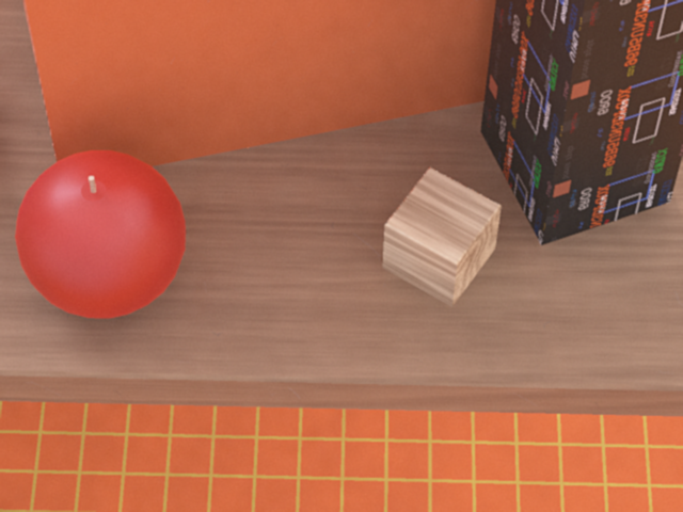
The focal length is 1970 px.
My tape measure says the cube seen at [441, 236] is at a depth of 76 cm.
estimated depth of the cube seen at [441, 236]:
76 cm
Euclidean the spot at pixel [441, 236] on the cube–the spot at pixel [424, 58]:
8.3 cm
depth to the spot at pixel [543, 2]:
70.5 cm
